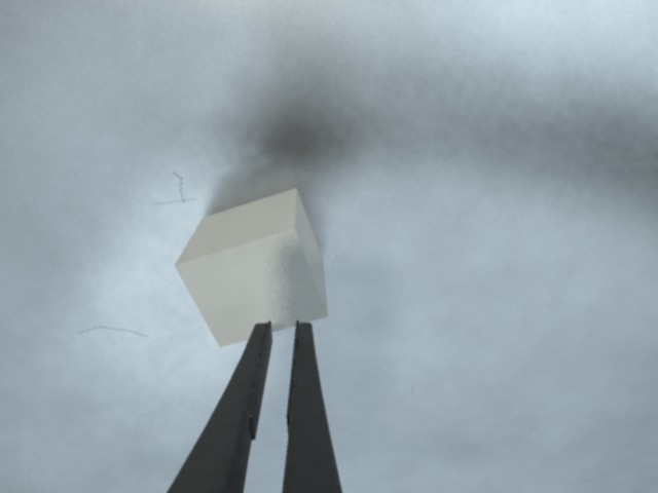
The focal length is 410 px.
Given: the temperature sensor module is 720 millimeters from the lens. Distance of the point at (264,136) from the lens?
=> About 128 millimeters.
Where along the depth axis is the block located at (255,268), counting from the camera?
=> About 110 millimeters.
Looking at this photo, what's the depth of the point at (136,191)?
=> About 134 millimeters.
